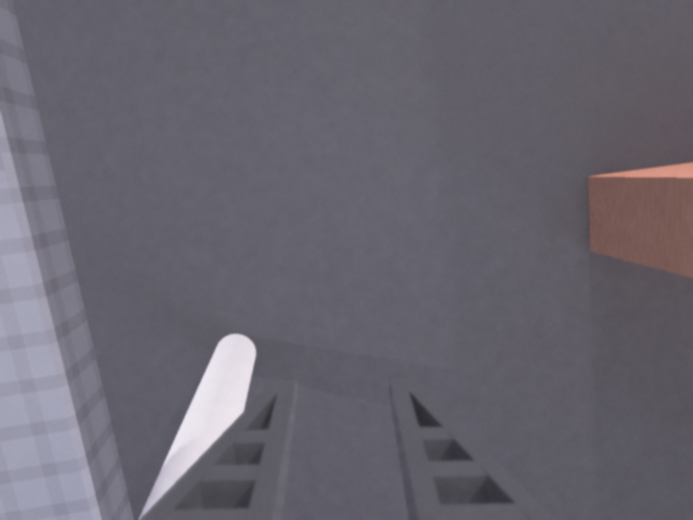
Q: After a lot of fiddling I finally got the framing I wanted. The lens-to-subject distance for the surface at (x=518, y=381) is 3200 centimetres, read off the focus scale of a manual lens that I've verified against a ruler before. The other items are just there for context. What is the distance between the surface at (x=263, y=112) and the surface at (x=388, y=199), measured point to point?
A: roughly 33 centimetres
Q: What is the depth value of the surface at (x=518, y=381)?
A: 3200 centimetres can't be right. It looks like about 120.6 centimetres.
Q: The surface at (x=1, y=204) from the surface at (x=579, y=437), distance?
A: roughly 139.1 centimetres
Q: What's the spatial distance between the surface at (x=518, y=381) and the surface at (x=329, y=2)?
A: roughly 97.5 centimetres
